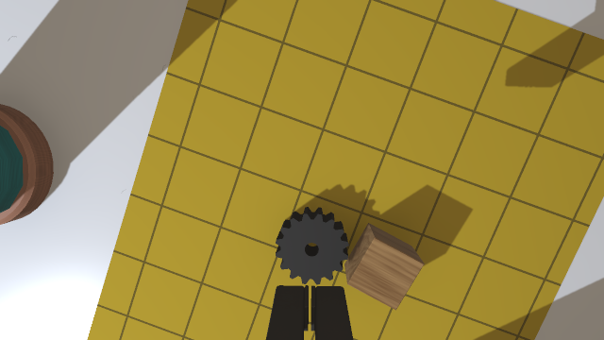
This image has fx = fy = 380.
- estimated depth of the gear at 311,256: 26 centimetres
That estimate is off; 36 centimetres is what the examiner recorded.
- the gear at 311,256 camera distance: 36 centimetres
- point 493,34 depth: 35.4 centimetres
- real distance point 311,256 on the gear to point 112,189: 21.8 centimetres
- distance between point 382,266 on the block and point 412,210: 7.3 centimetres
